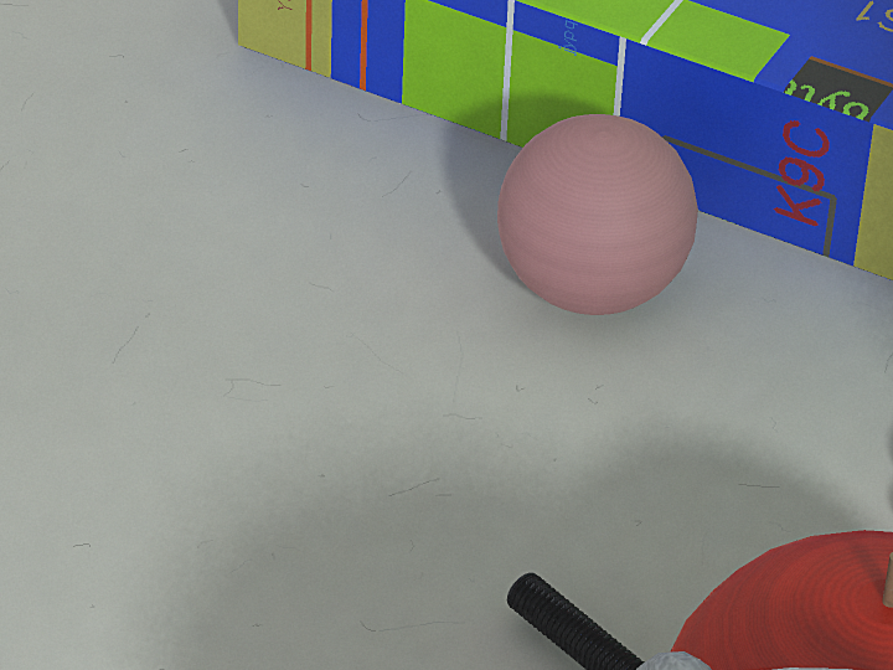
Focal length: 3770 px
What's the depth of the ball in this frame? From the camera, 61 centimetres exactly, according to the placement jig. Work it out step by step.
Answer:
Depth = 61.0 cm (your figure)
Answer: 61.0 cm
